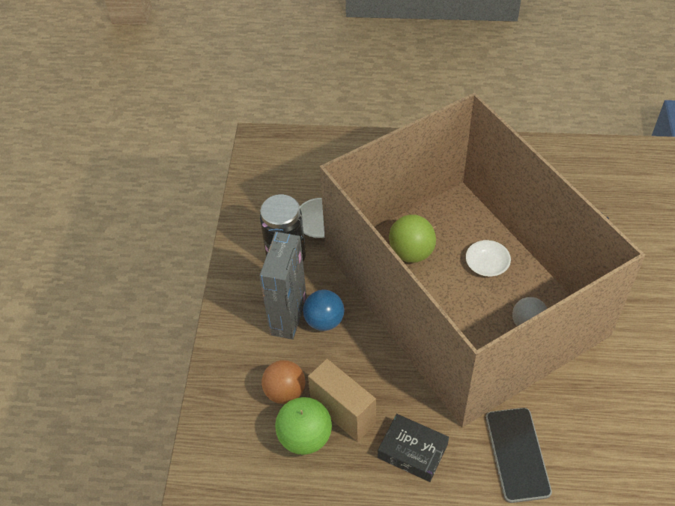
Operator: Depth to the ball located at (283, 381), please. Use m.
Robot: 1.31
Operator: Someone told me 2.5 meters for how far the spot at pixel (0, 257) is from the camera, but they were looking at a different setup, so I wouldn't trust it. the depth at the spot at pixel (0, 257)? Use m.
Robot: 2.57
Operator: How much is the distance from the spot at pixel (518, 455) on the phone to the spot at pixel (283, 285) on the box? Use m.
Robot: 0.43
